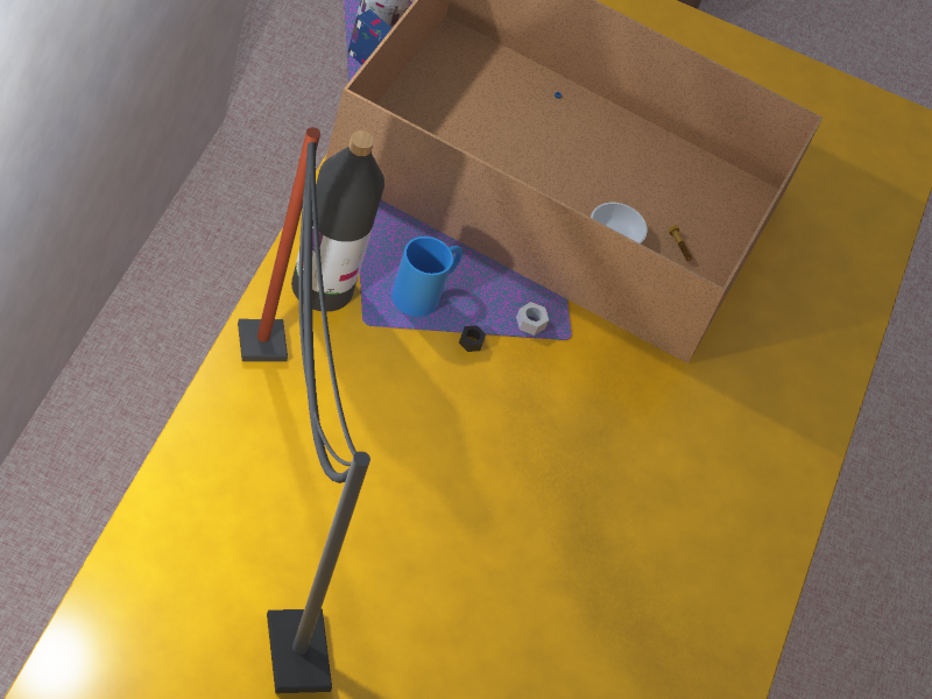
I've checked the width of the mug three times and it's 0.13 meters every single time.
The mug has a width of 0.13 meters.
